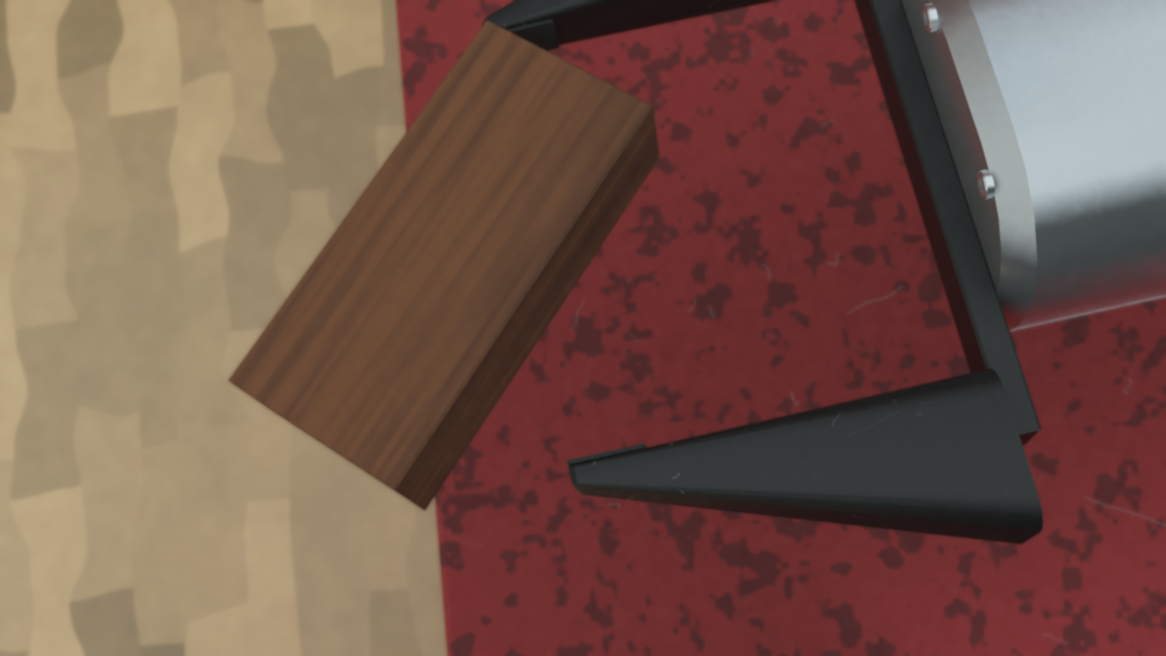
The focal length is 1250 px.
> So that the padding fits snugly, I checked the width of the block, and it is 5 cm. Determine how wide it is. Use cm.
5 cm.
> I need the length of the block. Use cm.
9.8 cm.
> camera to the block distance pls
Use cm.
26.4 cm.
